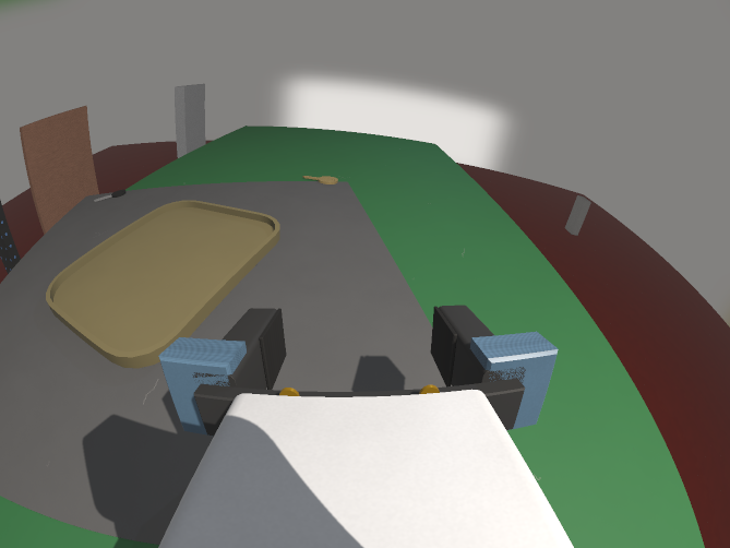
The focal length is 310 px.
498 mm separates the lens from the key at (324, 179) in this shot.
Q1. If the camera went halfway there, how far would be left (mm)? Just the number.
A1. 249

